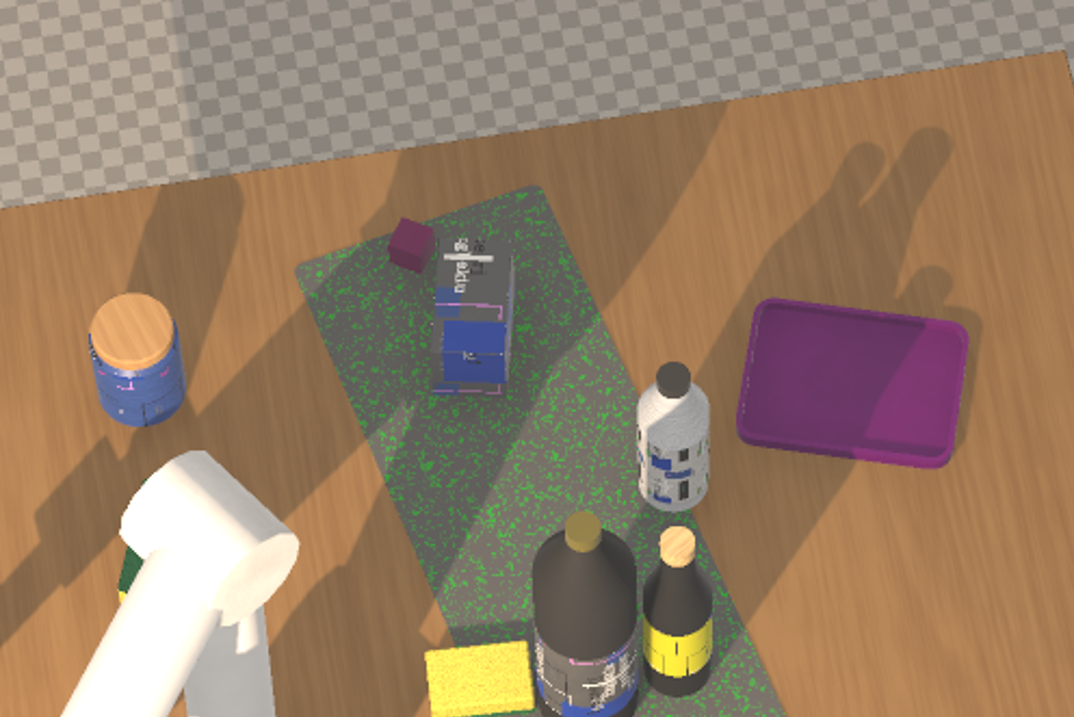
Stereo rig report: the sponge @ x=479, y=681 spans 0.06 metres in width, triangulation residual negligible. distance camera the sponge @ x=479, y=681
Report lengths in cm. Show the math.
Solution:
True size ≈ 6.0 cm (from the question)
Edges: (476, 645), (484, 716)
Size in pixels = √((484 - 476)² + (716 - 645)²) = 71 px
Focal length ≈ 5550 px
Depth = focal length · true size / size in pixels = 5550 · 6.0 / 71 = 469.0 cm
